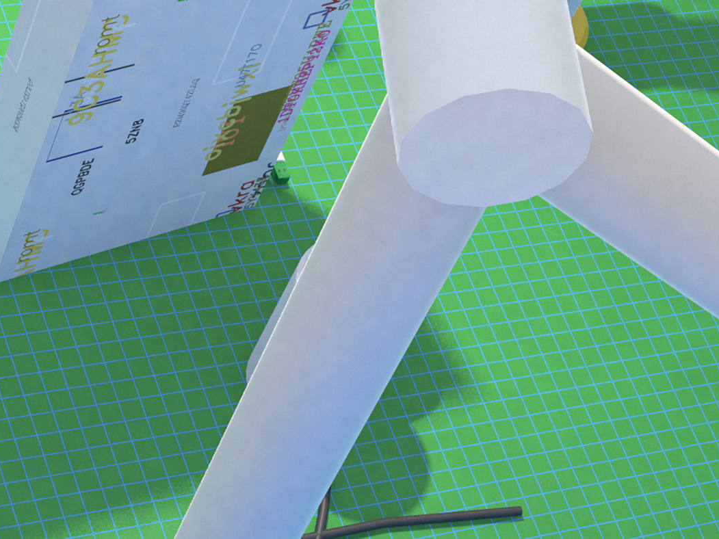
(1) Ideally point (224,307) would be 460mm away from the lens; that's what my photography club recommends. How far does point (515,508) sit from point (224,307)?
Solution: Estimated: 206mm.
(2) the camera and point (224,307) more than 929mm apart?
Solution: Yep.
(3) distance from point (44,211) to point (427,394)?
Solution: Around 256mm.
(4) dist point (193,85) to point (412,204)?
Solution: Somewhere around 518mm.
